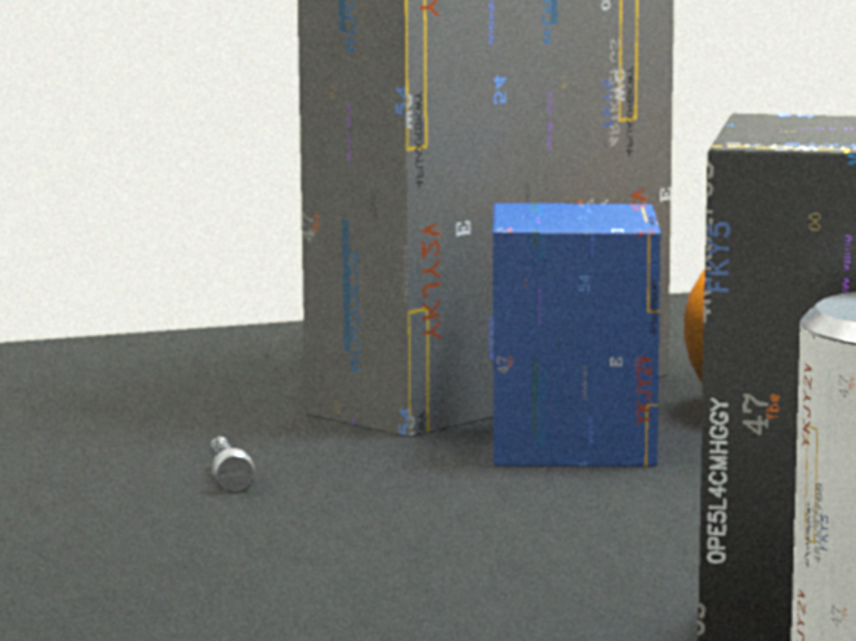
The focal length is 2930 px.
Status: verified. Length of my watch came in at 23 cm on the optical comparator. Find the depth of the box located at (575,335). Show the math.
Physical span ≈ 10.3 cm
Opposite edges: (576, 205), (576, 466)
Span in pixels = 466 − 205 = 261 px
Depth = focal length × physical span ÷ span in pixels = 2930 × 10.3 ÷ 261 = 115.6 cm
